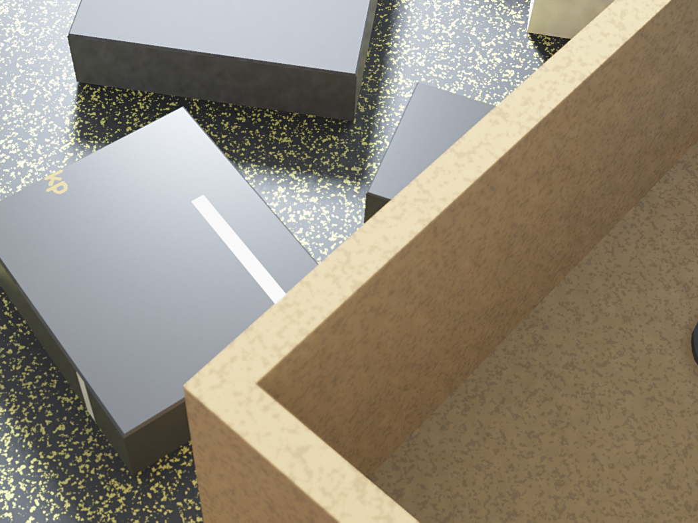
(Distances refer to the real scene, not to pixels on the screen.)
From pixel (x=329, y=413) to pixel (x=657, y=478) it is 12.1 centimeters.
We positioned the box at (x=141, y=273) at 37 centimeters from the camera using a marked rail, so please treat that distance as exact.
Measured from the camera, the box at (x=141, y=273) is 37 centimeters away.
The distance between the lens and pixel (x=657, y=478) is 36.5 centimeters.
